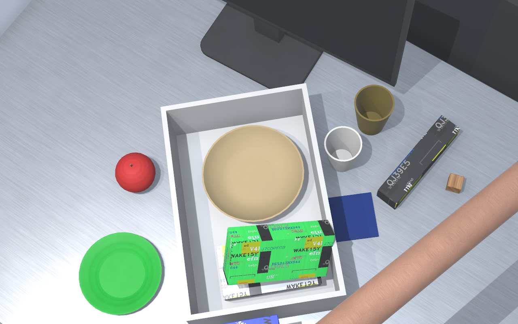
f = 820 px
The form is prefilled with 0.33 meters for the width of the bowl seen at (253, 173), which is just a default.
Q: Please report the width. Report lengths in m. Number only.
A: 0.18
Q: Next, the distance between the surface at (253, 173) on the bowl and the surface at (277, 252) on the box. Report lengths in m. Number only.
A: 0.23
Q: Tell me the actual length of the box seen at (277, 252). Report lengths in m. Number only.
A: 0.18
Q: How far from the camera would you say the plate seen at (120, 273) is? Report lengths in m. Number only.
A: 1.46
